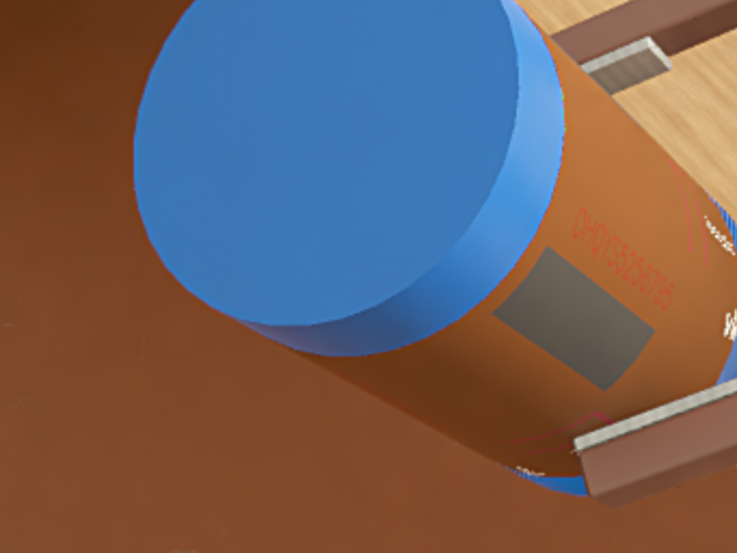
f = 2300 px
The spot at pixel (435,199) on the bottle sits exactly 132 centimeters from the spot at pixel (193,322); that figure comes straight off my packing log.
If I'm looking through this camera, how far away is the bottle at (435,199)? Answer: Roughly 29.2 centimeters.
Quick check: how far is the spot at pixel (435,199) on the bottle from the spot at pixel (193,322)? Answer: 132 centimeters.
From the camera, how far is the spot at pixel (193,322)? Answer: Roughly 160.4 centimeters.
